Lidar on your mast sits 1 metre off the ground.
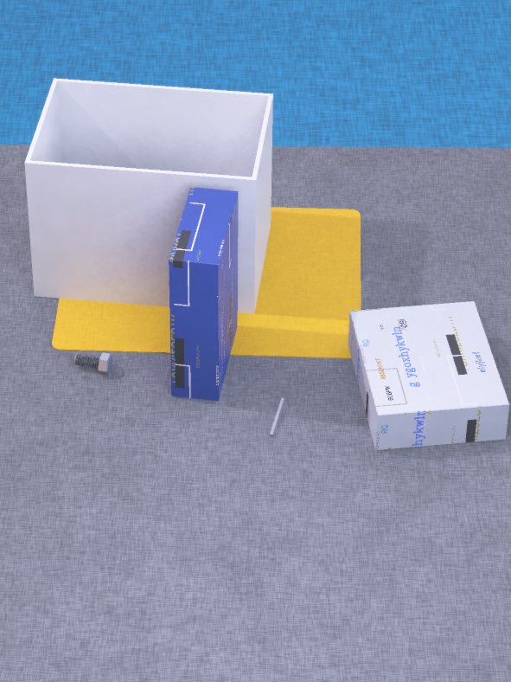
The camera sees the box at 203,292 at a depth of 2.62 metres.
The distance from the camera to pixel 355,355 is 2.76 metres.
